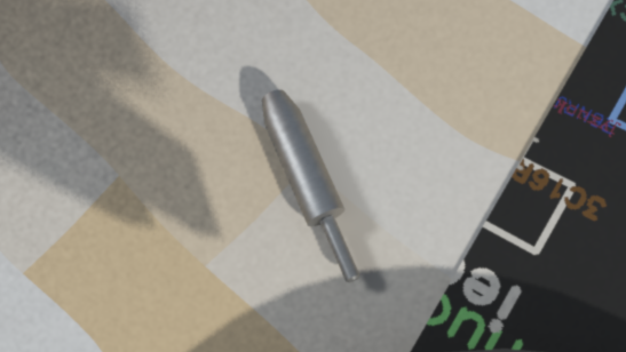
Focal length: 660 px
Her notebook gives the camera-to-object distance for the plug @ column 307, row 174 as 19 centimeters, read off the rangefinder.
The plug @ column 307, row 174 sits 19 centimeters from the camera.
